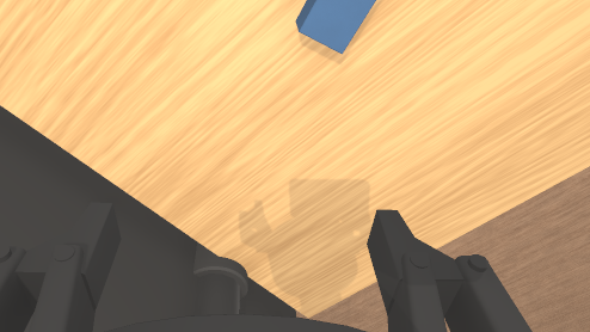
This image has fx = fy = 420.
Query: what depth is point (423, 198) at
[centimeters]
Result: 53.2
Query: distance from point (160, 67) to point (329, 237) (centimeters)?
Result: 30.3
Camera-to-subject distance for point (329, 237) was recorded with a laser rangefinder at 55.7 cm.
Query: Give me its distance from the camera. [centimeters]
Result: 55.7
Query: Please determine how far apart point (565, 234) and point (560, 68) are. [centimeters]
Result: 136.3
